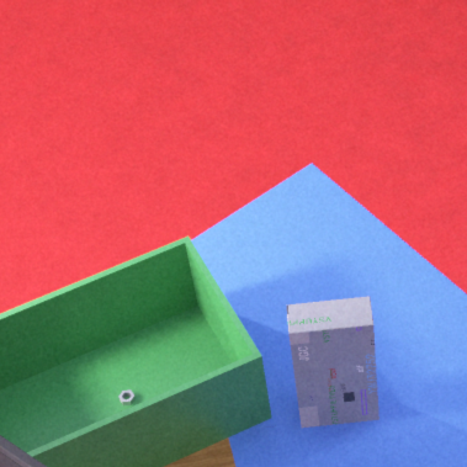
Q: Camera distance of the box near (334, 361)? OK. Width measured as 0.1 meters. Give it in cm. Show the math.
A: Real size = 10.0 cm (your figure)
Opposite edges: (293, 366), (375, 357)
Size in the image = sqrt((375 - 293)^2 + (366 - 357)^2) = 82 px
Focal length: about 1520 px
Distance from the camera = focal length * real size / size in the image = 1520 * 10.0 / 82 = 185.4 cm
